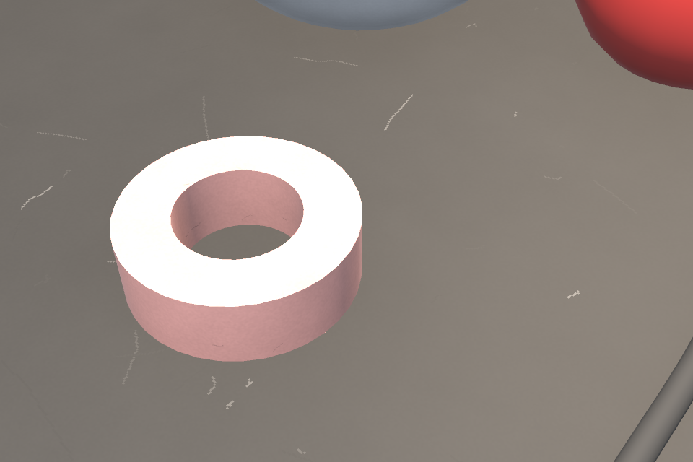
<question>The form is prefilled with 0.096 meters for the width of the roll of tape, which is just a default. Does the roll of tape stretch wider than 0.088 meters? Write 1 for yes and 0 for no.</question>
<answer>0</answer>
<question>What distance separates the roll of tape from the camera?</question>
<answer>0.191 meters</answer>
